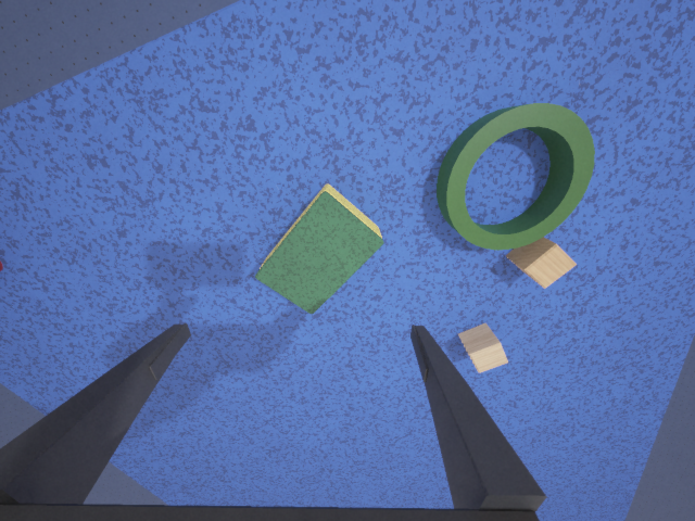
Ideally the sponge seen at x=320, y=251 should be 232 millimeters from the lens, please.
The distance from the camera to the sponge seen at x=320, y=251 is 196 millimeters.
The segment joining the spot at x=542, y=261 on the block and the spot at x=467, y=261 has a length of 56 millimeters.
